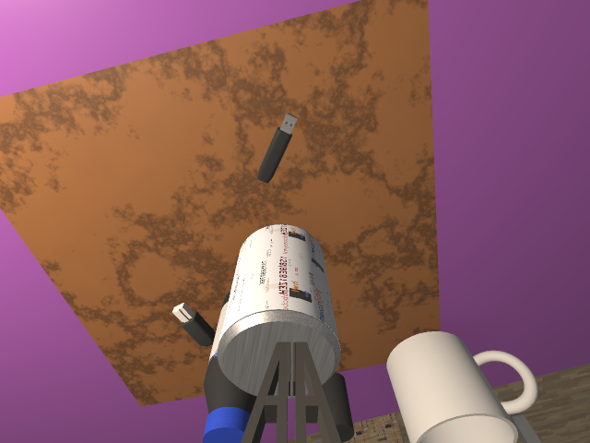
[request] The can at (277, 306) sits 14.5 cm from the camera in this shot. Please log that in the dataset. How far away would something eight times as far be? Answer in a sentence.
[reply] It works out to 116 cm.
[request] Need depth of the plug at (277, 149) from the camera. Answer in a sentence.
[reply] That's 18.6 cm.
